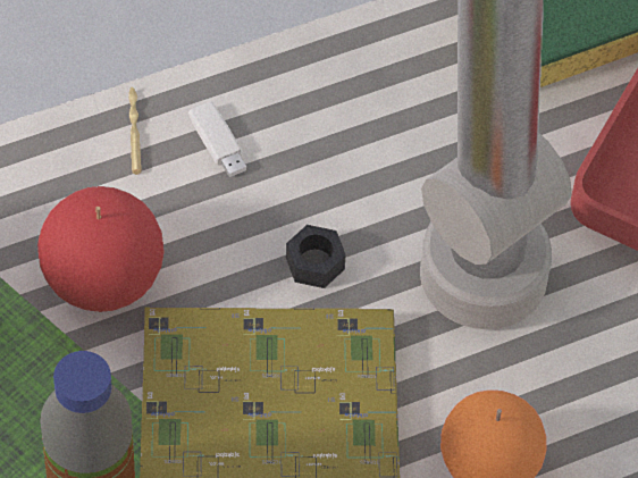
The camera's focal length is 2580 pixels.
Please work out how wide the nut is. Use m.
0.04 m
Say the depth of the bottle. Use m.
1.36 m
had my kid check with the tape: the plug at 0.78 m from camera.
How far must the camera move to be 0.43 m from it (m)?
0.35 m
